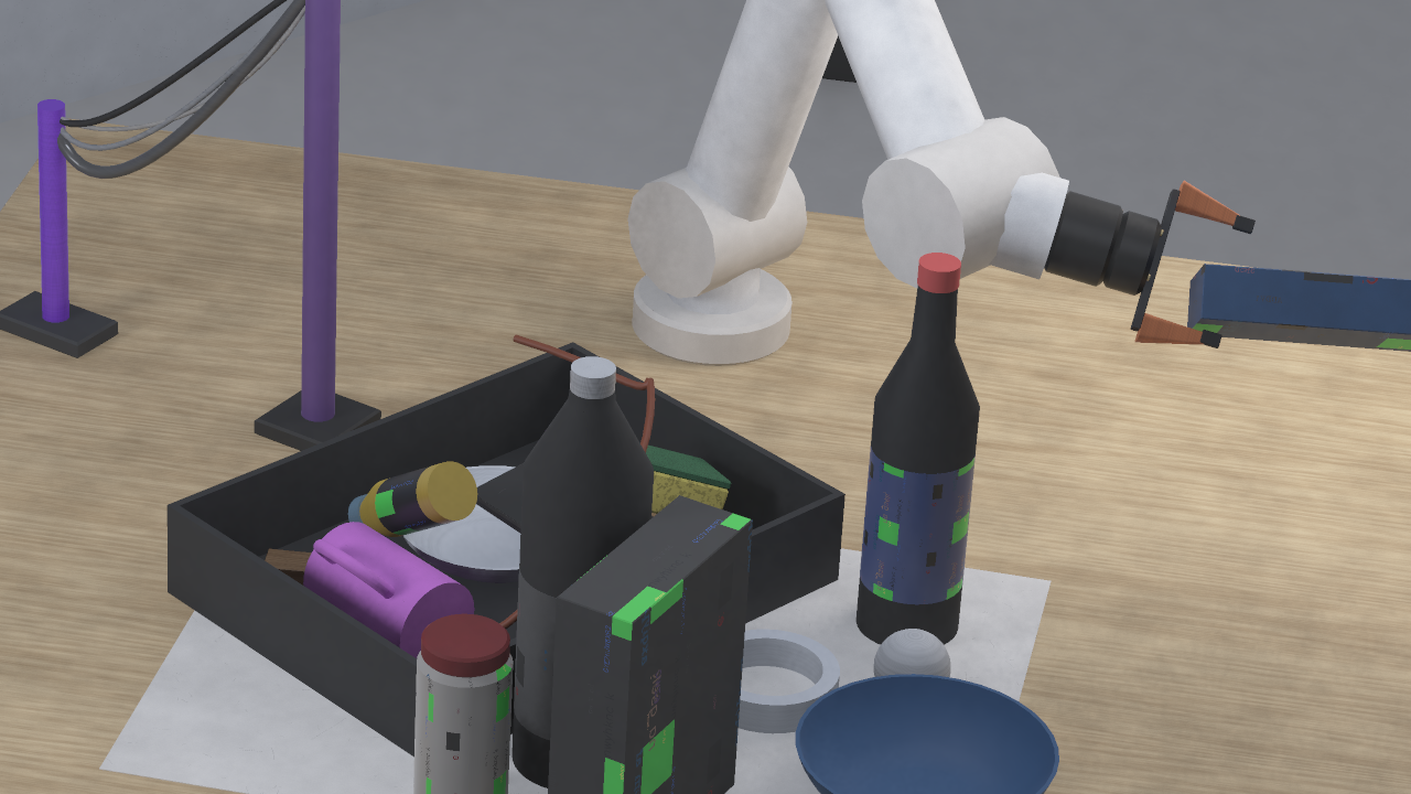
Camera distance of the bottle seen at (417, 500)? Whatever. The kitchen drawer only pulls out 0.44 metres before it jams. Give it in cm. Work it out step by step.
Real size ≈ 4.2 cm
Edge pixels: (404, 474), (420, 529)
Apparent size = √((420 − 404)² + (529 − 474)²) = 57 px
Focal length ≈ 4280 px
Distance from the camera = focal length × real size ÷ apparent size = 4280 × 4.2 ÷ 57 = 315.4 cm
